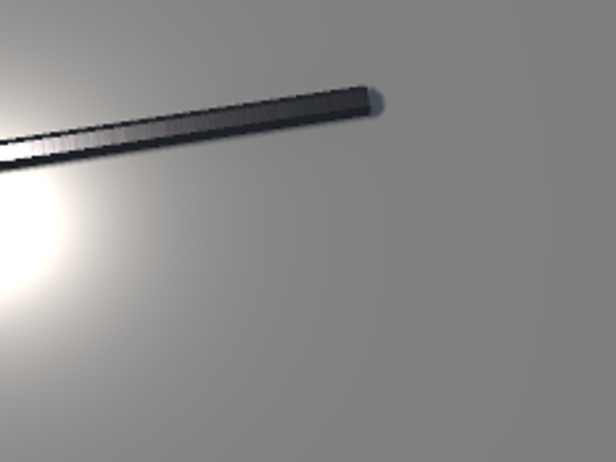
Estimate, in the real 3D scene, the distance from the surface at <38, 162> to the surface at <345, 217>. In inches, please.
About 1.8 inches
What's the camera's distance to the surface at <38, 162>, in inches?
About 5.8 inches
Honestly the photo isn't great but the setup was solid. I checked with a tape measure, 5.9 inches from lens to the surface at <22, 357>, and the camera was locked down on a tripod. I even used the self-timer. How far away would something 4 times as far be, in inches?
23.6 inches
